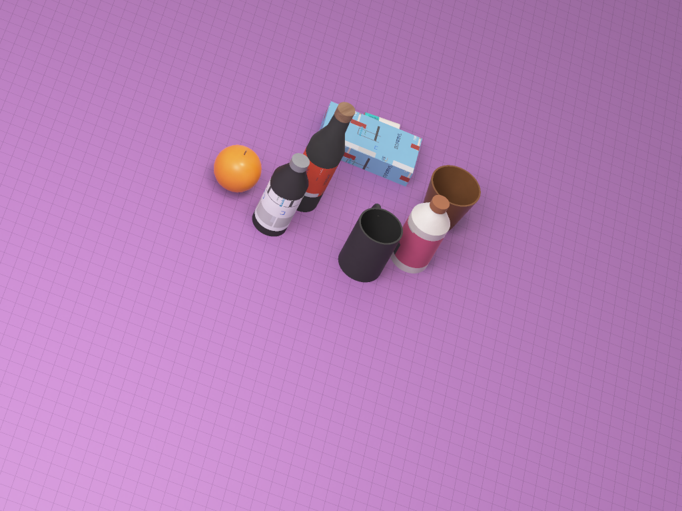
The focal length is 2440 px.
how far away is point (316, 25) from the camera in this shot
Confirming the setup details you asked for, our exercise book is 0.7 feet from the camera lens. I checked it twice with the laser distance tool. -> Around 14.3 feet.
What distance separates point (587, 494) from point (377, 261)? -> My estimate is 1.7 feet.
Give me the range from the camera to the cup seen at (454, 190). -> I'd estimate 13.6 feet.
